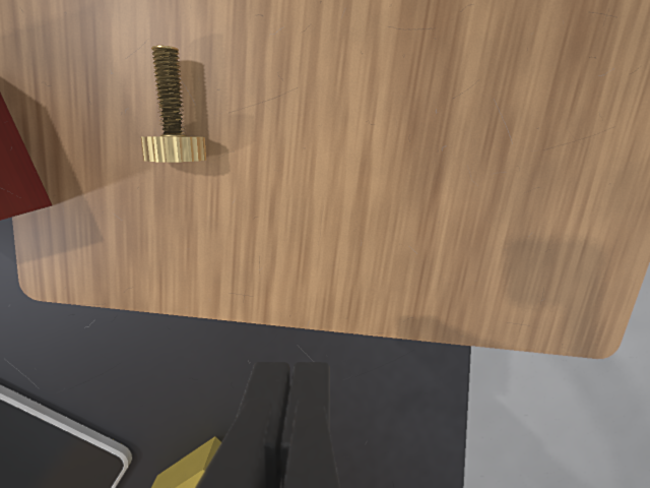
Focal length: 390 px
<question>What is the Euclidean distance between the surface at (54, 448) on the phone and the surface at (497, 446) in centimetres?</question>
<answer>127.1</answer>
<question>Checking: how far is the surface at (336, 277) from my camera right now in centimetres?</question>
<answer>22.1</answer>
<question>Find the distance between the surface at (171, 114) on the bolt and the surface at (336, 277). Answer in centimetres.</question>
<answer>11.8</answer>
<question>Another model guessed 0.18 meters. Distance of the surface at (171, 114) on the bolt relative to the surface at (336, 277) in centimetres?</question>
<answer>11.8</answer>
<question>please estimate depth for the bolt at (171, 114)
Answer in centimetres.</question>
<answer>18</answer>
